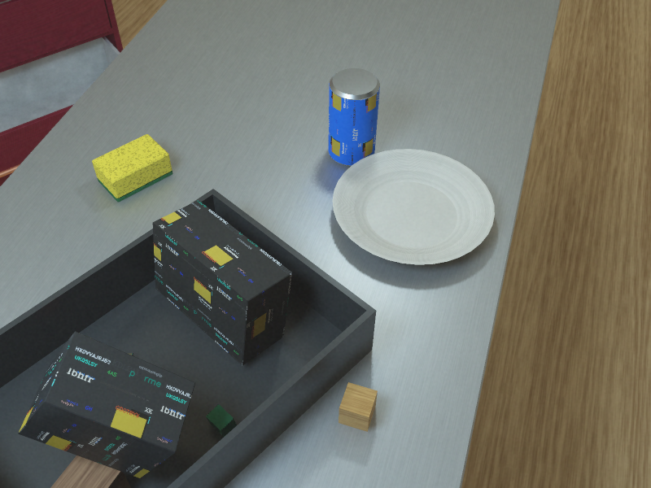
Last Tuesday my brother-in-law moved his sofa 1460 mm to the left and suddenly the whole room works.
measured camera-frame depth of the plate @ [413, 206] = 941 mm
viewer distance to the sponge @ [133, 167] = 936 mm
